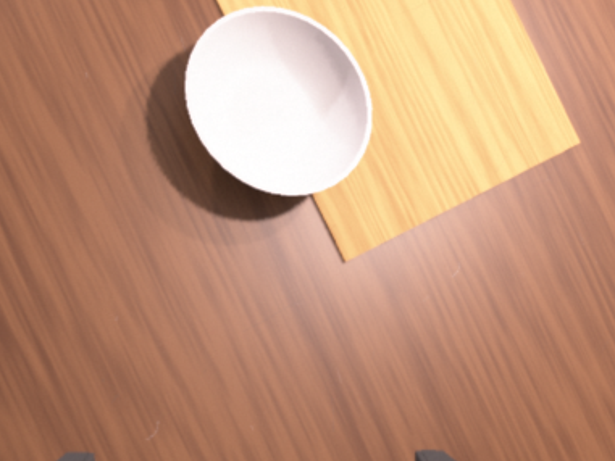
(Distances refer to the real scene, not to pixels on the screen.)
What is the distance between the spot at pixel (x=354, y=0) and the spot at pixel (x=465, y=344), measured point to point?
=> Roughly 286 mm in a straight line.
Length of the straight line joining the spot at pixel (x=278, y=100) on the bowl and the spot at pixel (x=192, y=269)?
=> I'd say 142 mm.
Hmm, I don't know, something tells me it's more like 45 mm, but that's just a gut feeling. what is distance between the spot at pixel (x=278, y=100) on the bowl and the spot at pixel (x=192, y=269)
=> Close to 142 mm.
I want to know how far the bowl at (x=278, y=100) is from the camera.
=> Estimated at 439 mm.
